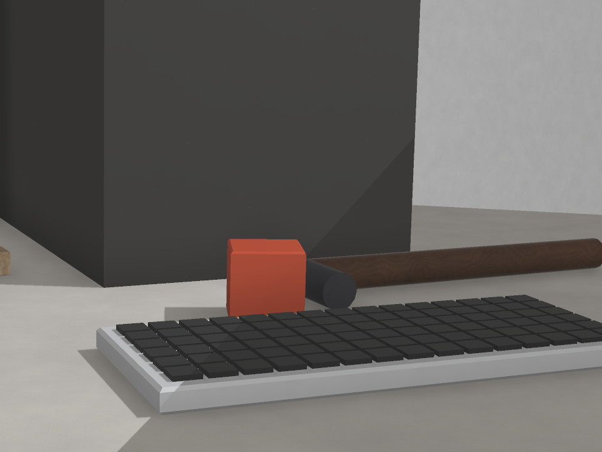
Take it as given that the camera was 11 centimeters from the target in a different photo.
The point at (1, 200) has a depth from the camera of 117 centimeters.
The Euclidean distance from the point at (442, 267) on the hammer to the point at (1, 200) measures 48 centimeters.
